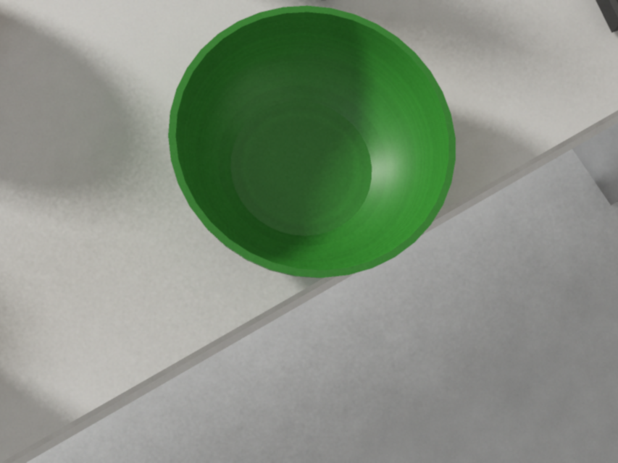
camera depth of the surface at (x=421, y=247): 45.5 in.
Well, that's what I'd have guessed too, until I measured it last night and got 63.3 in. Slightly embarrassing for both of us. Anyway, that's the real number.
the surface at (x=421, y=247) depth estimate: 63.3 in.
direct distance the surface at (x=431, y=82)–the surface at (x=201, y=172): 5.7 in.
